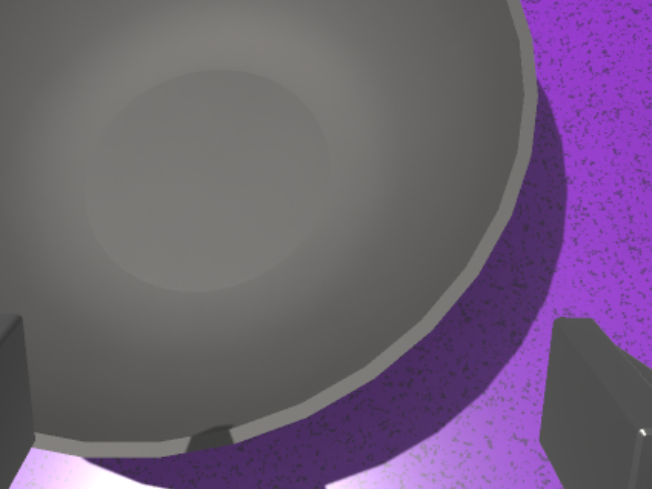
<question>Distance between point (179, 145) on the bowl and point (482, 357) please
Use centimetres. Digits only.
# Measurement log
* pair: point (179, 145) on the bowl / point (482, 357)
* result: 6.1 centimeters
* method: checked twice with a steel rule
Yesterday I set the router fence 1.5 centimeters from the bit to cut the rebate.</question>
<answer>6.1</answer>
